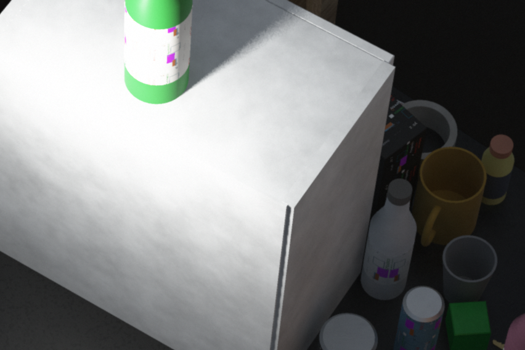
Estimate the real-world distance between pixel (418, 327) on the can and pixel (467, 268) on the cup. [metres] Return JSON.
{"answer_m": 0.19}
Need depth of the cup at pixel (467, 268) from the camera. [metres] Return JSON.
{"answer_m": 3.48}
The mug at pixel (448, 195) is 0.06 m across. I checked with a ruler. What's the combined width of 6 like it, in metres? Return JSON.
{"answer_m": 0.36}
